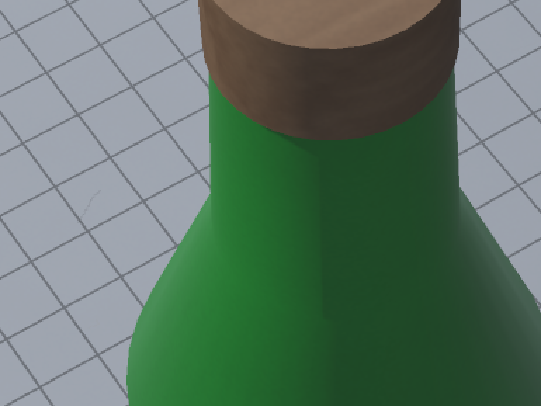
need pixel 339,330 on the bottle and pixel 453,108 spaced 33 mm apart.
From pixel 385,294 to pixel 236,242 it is 20 mm.
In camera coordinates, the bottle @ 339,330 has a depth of 333 mm.
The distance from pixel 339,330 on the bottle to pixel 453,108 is 34 mm.
